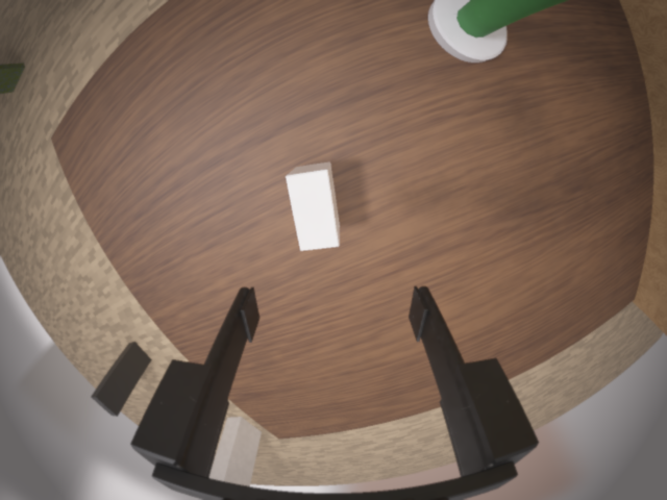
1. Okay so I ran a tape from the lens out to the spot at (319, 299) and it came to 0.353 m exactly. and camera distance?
0.353 m
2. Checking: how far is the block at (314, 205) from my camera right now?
0.237 m
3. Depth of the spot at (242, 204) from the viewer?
0.298 m
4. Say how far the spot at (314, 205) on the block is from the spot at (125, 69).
0.321 m
